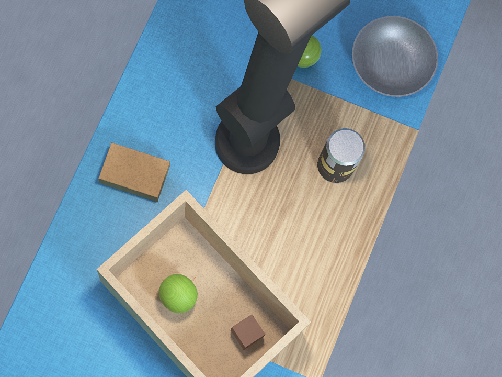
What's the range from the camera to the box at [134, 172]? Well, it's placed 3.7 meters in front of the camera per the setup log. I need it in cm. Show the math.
Depth = 370.0 cm (as stated)
Answer: 370.0 cm
